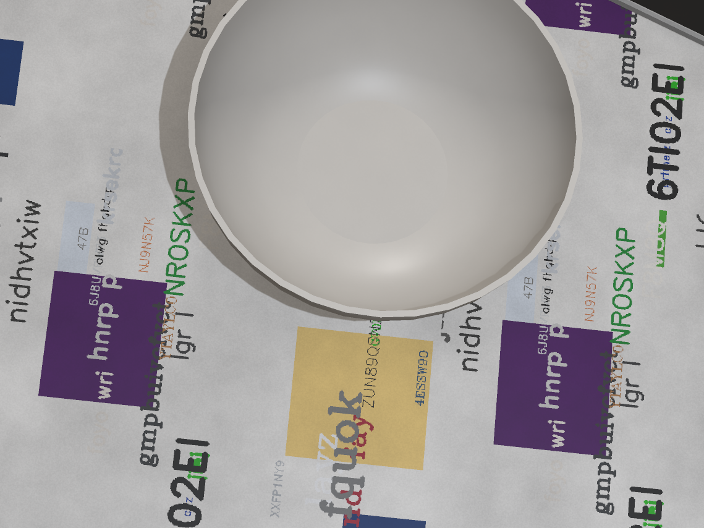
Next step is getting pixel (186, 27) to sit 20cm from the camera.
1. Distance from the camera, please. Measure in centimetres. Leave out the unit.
119.5
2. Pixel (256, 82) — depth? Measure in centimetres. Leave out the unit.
116.6
